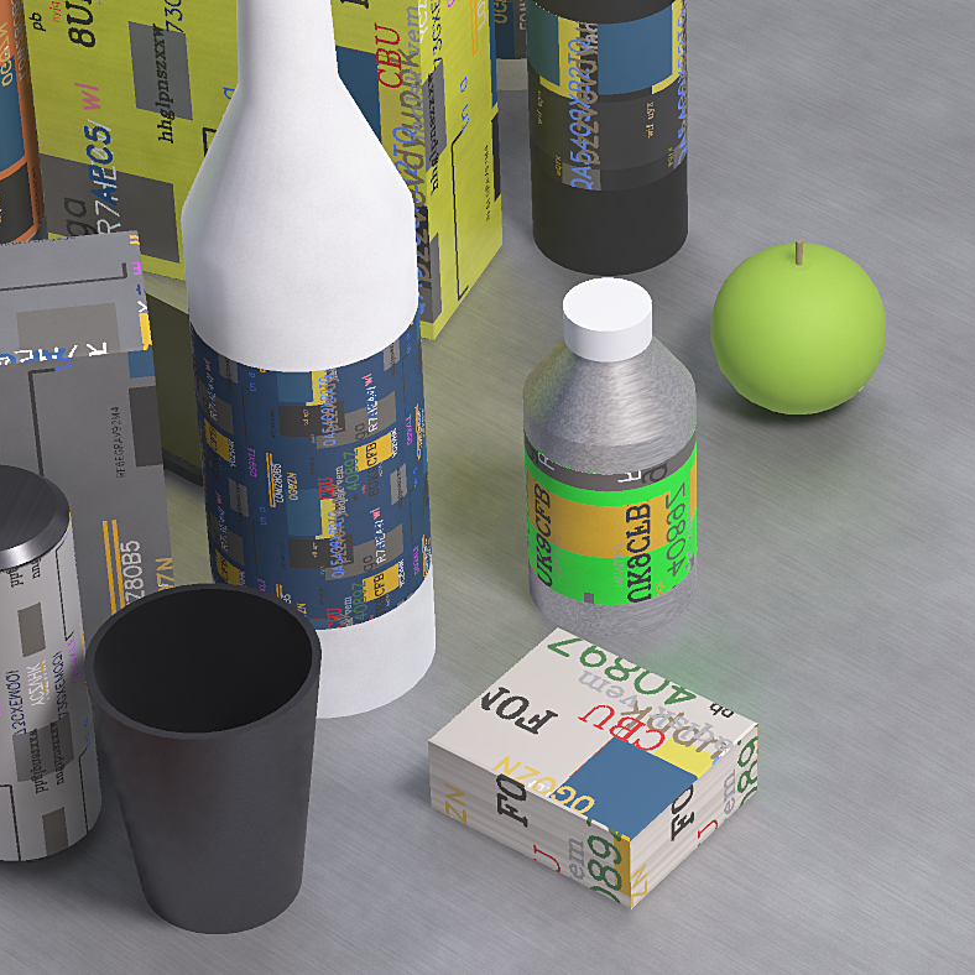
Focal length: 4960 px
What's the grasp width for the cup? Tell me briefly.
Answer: Edge to edge, the cup spans 0.07 metres.
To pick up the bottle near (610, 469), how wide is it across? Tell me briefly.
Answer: The physical width of the bottle near (610, 469) comes out to 0.06 metres.
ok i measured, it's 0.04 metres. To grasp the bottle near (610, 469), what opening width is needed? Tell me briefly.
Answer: The true width of the bottle near (610, 469) is 0.04 metres.
